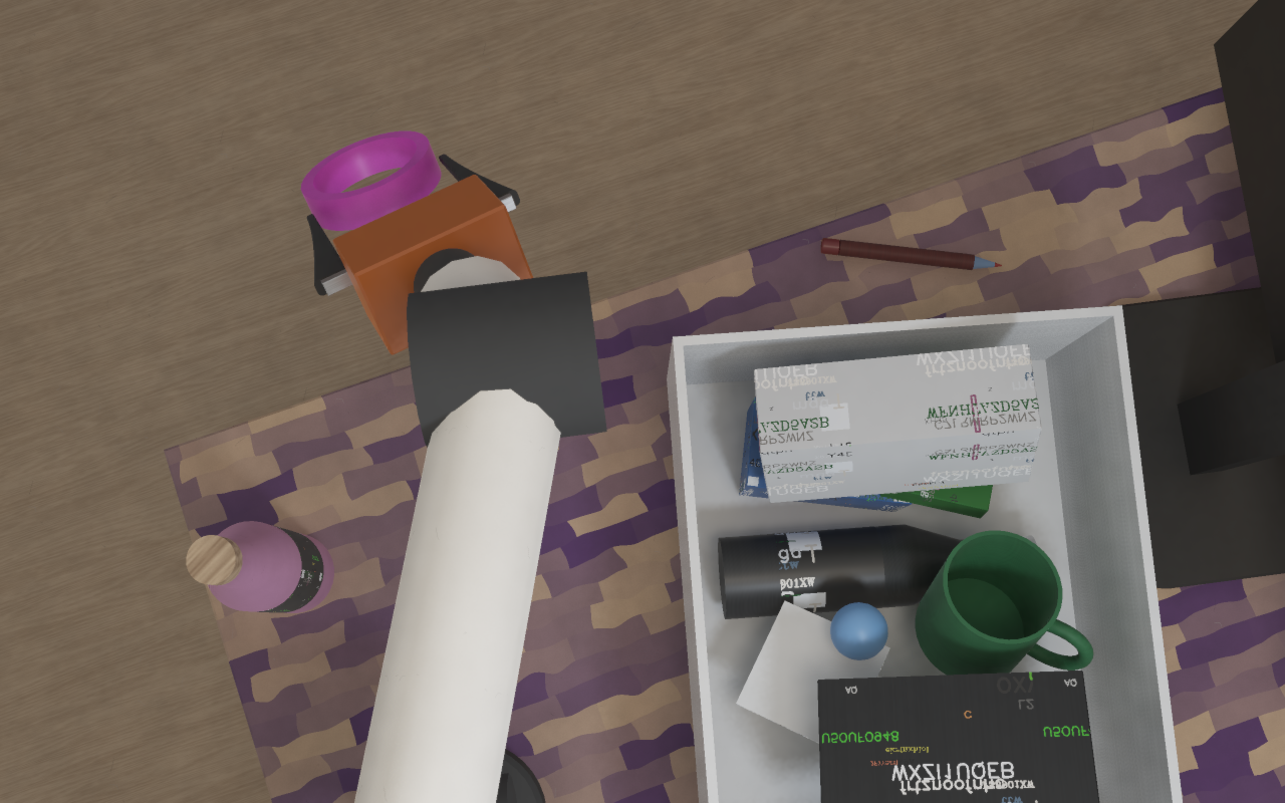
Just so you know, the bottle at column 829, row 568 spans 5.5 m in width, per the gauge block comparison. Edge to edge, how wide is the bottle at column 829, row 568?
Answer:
That 5.5 m doesn't fit this picture. I'd estimate 5.5 cm.
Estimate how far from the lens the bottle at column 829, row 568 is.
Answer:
approximately 108.4 cm
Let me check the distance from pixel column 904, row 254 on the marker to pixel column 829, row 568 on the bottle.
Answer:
approximately 25.9 cm
